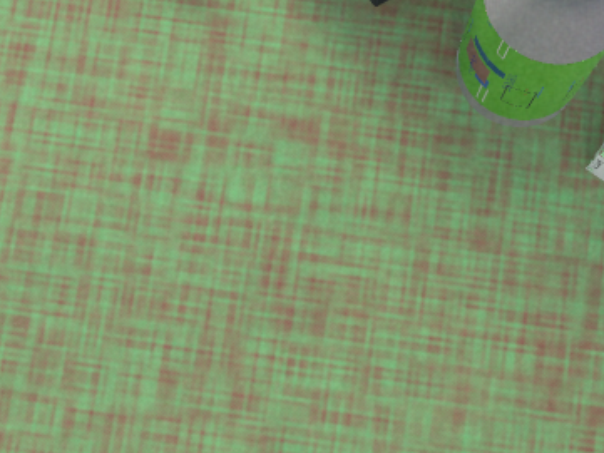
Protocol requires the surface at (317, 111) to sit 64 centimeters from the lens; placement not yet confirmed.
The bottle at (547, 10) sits 58.5 centimeters from the camera.
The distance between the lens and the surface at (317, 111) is 73.4 centimeters.
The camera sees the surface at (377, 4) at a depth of 73.6 centimeters.
